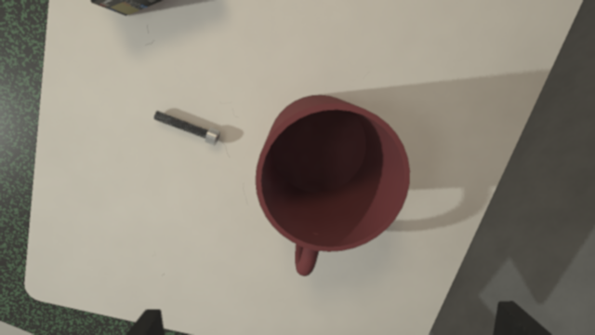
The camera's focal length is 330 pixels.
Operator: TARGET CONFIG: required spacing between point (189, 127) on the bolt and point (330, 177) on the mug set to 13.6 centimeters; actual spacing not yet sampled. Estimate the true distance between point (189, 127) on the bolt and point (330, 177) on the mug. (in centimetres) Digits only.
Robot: 11.5
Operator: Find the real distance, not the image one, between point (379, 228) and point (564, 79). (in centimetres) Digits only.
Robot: 68.7
